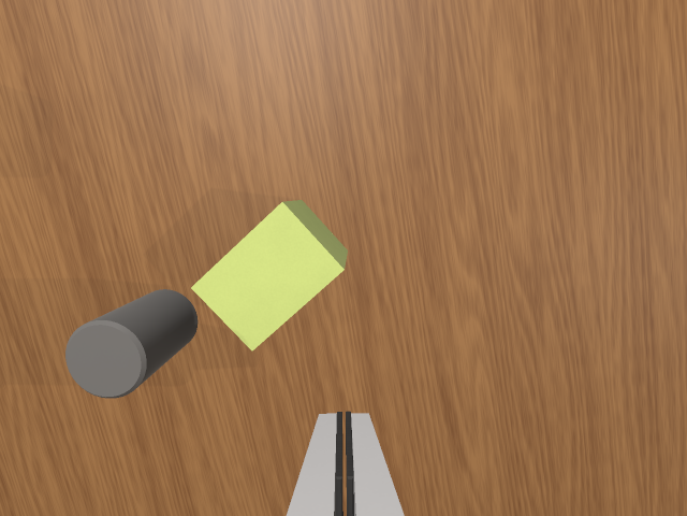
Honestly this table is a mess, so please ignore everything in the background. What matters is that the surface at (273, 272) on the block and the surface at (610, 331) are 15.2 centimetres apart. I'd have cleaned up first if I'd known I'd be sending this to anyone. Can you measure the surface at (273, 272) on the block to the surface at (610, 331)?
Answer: 15.2 centimetres, going by the figure you gave.
